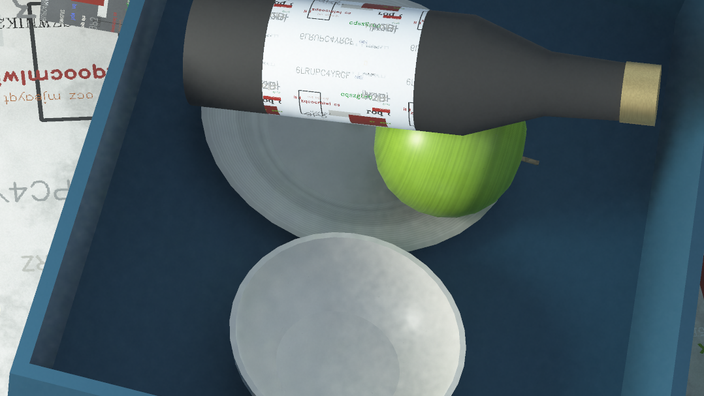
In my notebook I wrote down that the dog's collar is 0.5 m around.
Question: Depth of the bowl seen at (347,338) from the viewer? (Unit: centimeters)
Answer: 115.9 cm

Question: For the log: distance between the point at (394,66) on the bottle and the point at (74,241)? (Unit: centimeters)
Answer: 17.5 cm

